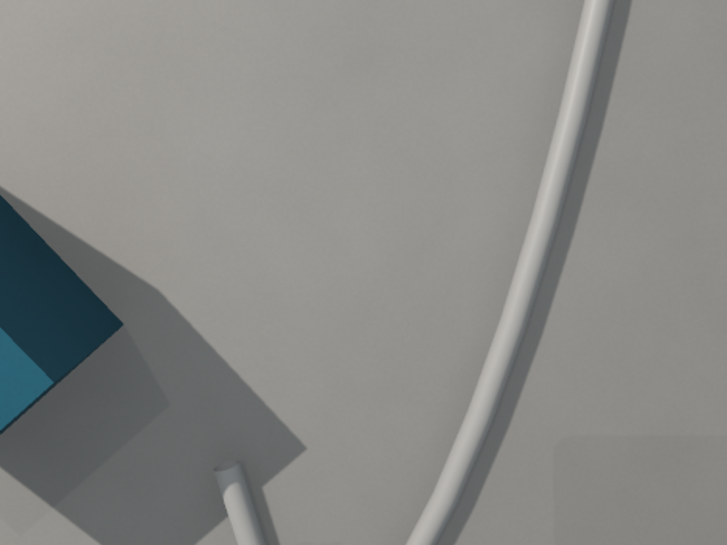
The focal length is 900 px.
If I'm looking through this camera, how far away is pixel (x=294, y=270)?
20.9cm or so.
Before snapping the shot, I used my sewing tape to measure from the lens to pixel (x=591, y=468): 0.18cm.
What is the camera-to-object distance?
About 21.7cm, going by the photo. Is 0.18cm a typo?
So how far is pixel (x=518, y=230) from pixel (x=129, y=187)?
It's about 9cm.
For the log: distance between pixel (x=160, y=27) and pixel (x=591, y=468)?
roughly 14.4cm
